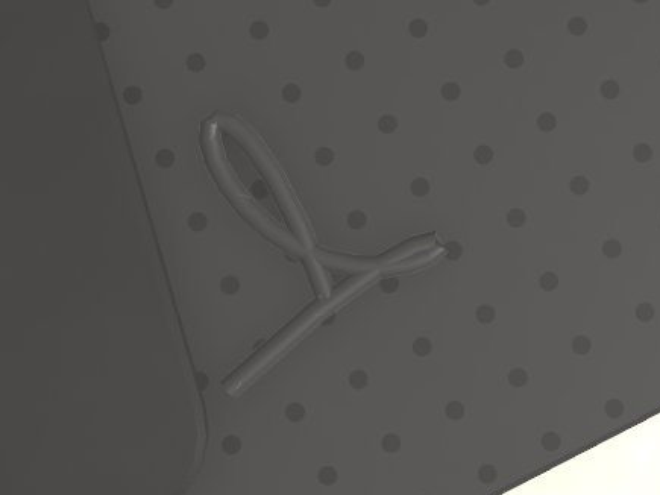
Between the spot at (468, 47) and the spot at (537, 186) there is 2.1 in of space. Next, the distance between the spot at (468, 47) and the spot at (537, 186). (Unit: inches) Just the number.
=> 2.1
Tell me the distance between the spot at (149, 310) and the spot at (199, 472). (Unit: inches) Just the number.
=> 2.3
